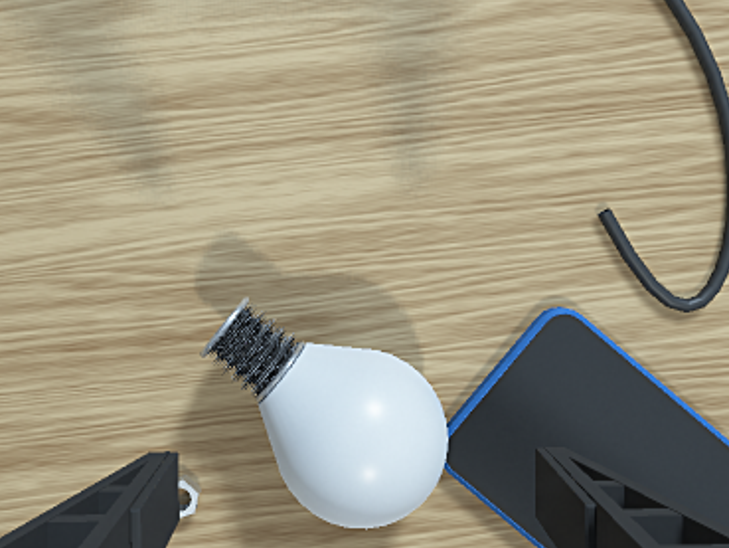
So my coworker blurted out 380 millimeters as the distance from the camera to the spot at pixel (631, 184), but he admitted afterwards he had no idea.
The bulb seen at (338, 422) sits 234 millimeters from the camera.
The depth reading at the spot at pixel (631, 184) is 293 millimeters.
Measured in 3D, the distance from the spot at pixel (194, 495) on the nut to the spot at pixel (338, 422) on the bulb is 81 millimeters.
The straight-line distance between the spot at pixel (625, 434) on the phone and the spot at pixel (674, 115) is 120 millimeters.
